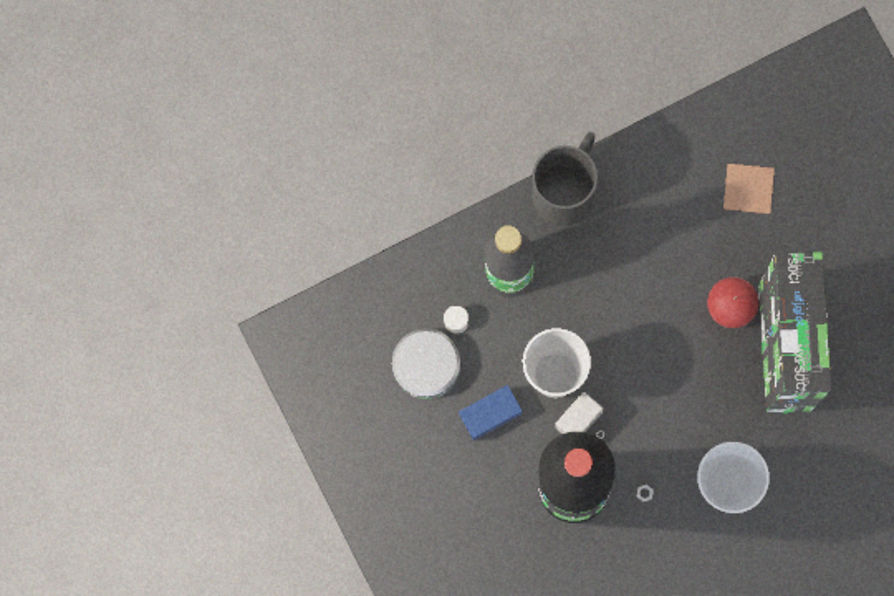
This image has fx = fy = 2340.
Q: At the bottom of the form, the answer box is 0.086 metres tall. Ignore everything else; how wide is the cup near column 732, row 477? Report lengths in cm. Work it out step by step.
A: Depth ≈ 287.8 cm
Edge pixels: (708, 452), (758, 502)
Size in the image = √((758 − 708)² + (502 − 452)²) = 71 px
Physical size = depth × size in the image ÷ focal length = 287.8 × 71 ÷ 2340 = 8.7 cm
